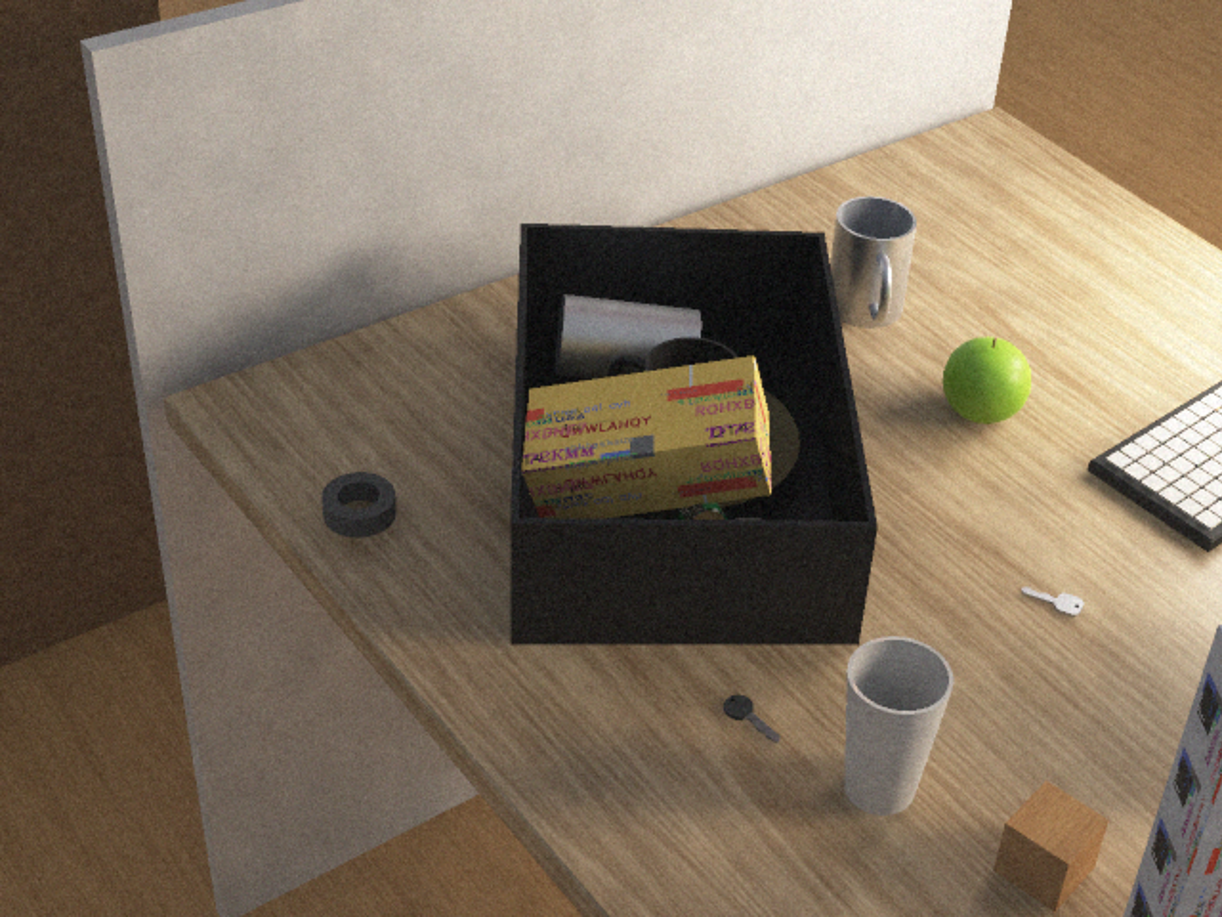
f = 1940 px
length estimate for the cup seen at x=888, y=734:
0.12 m
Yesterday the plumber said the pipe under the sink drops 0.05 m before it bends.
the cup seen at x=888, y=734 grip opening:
0.06 m
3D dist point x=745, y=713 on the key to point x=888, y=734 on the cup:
0.16 m
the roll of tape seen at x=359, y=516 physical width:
0.05 m
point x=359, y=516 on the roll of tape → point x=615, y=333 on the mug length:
0.26 m
